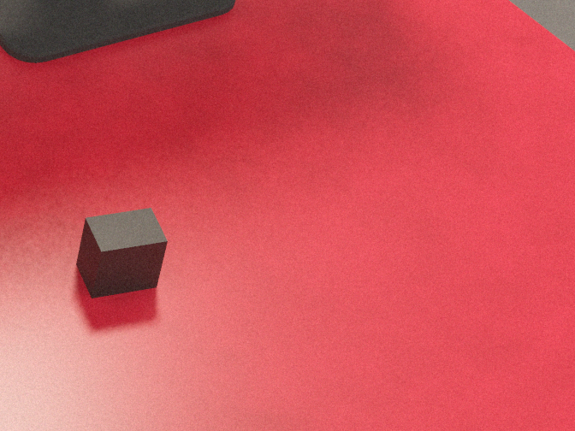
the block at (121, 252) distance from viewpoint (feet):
5.3
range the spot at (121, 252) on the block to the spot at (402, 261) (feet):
0.8
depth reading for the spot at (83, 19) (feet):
6.1
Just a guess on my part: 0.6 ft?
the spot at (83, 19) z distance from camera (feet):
6.1
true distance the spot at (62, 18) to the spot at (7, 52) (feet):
0.2
